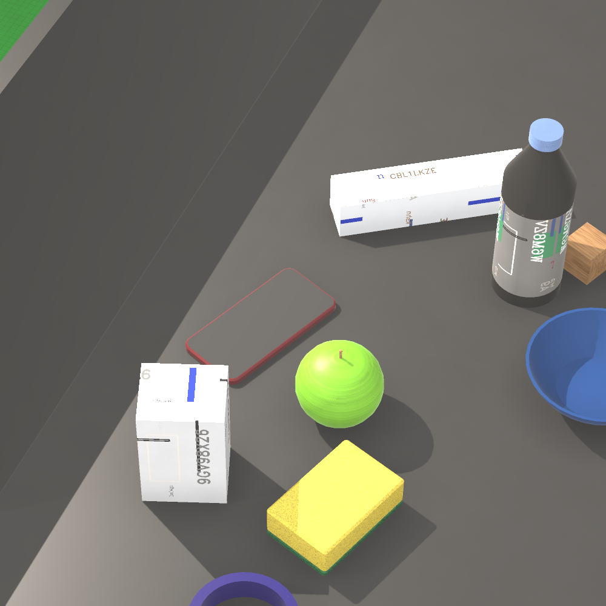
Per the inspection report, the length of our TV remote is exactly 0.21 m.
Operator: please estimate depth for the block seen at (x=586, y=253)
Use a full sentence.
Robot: The block seen at (x=586, y=253) sits 1.94 m from the camera.
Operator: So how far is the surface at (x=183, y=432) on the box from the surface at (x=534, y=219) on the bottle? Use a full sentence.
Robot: Going straight from the surface at (x=183, y=432) on the box to the surface at (x=534, y=219) on the bottle covers 0.39 m.
